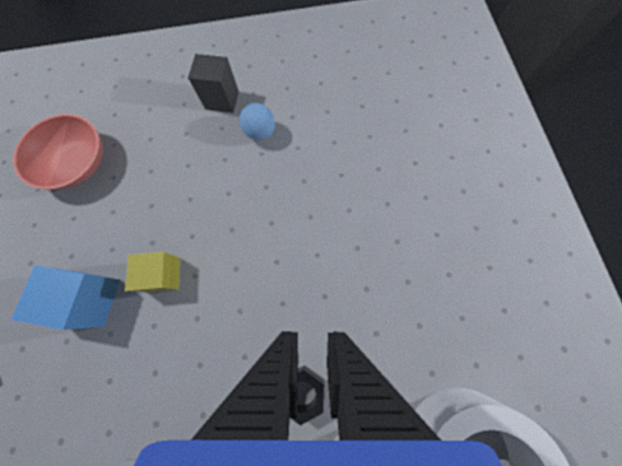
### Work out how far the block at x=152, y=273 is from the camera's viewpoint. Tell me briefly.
It's roughly 25.7 centimetres from the lens.

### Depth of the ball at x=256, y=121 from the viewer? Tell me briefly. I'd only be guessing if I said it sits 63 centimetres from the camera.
29.6 centimetres, roughly.

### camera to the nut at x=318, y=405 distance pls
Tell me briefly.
The depth is 23.9 centimetres.

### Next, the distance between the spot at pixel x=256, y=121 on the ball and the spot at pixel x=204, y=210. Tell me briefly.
Straight line: 11.4 centimetres.

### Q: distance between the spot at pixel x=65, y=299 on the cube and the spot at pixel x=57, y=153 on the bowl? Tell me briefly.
Straight line: 19.7 centimetres.

